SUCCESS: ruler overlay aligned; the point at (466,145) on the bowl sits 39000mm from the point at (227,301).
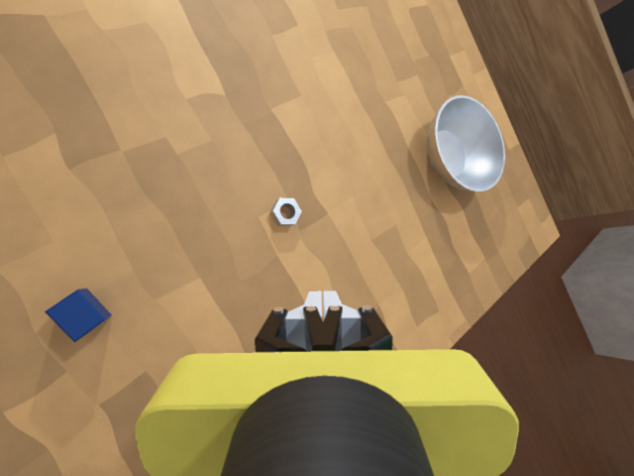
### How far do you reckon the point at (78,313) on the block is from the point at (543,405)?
That's roughly 1975mm.

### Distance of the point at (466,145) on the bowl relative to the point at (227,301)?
That 39000mm doesn't fit this picture. I'd estimate 376mm.

